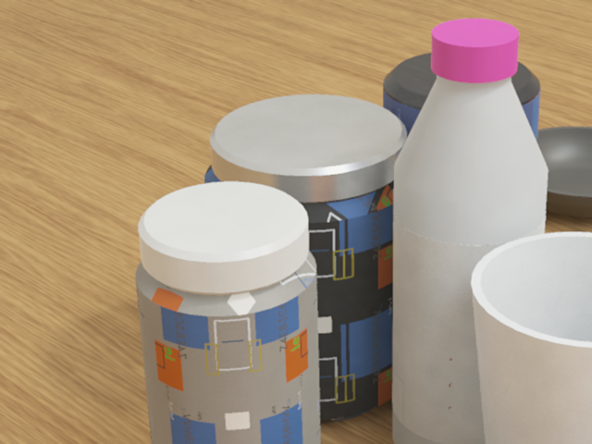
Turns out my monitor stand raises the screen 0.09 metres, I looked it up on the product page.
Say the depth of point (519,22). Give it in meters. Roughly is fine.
~0.99 metres
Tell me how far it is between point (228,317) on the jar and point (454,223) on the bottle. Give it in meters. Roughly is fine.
~0.1 metres
